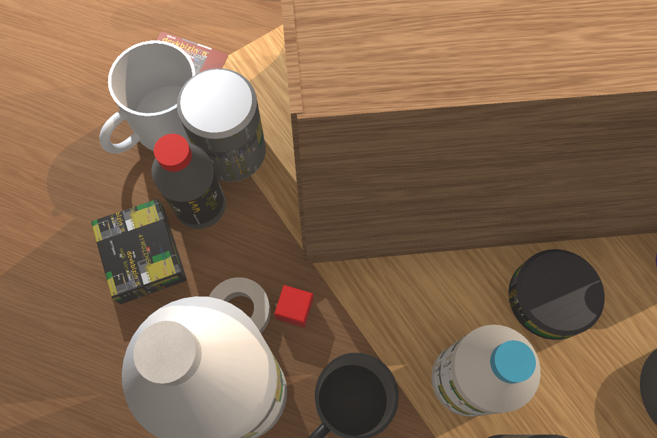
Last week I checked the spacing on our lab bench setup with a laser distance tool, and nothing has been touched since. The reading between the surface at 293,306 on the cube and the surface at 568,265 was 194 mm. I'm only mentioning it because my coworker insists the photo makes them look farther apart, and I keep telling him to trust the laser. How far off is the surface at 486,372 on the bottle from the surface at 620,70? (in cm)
Straight line: 17 cm.

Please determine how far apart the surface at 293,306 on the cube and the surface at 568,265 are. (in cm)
19.4 cm

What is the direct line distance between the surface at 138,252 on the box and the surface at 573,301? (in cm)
It comes to 30.5 cm.

